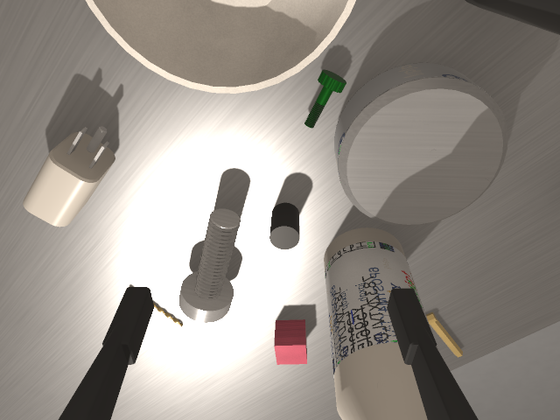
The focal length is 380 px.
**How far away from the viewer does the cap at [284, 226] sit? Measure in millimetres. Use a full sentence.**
Along the camera's viewing axis, the cap at [284, 226] is 233 mm out.

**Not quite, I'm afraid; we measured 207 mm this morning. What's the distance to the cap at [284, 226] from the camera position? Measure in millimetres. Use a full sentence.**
The range from the camera to the cap at [284, 226] is 207 mm.

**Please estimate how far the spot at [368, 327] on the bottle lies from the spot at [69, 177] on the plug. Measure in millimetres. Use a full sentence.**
In the real scene, the spot at [368, 327] on the bottle and the spot at [69, 177] on the plug are separated by 156 mm, point to point.

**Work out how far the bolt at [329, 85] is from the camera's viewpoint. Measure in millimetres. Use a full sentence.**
Along the camera's viewing axis, the bolt at [329, 85] is 174 mm out.

